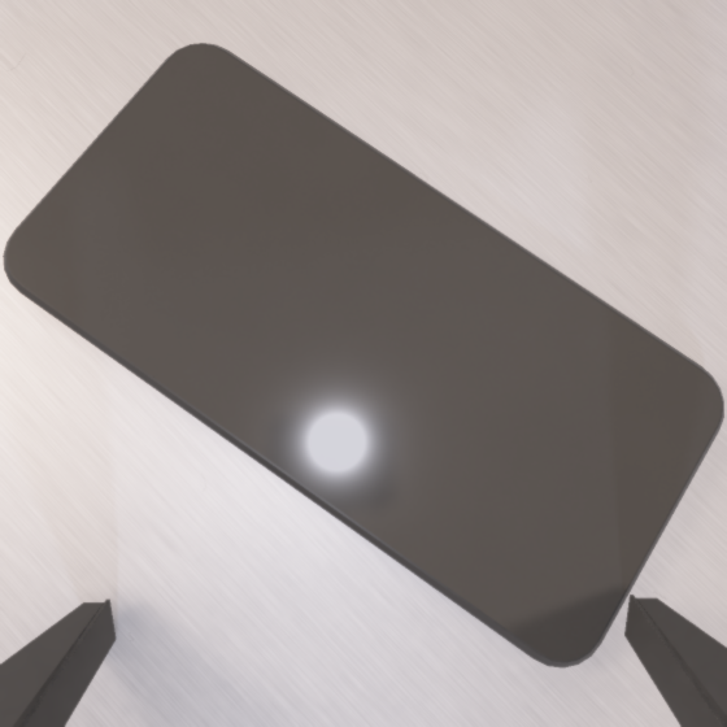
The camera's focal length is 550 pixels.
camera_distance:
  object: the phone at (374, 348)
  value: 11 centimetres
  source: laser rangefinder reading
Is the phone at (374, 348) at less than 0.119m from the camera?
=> yes
